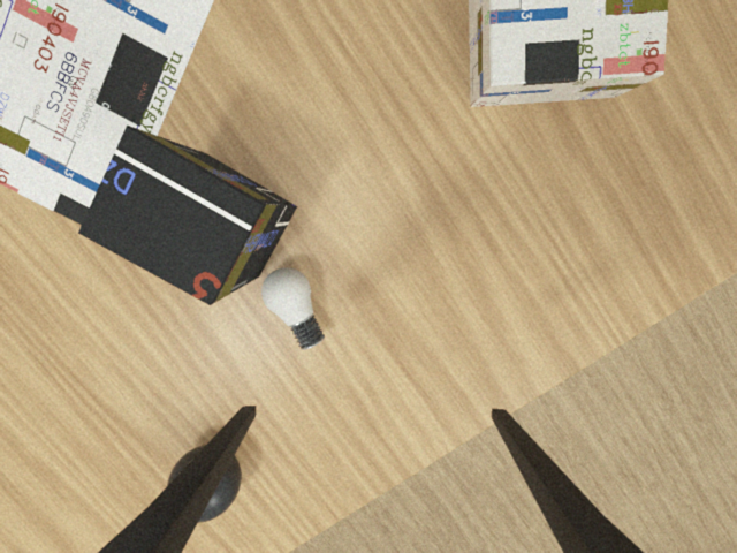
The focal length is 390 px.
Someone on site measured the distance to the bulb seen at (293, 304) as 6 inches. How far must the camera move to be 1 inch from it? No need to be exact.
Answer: 5 inches
